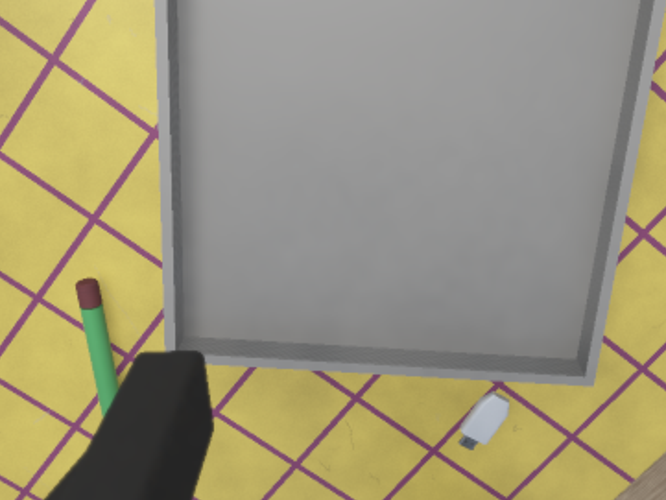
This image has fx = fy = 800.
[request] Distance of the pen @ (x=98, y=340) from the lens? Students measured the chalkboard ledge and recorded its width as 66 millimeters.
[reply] The camera is 364 millimeters from the pen @ (x=98, y=340).
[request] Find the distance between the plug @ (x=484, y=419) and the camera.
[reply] 372 millimeters.
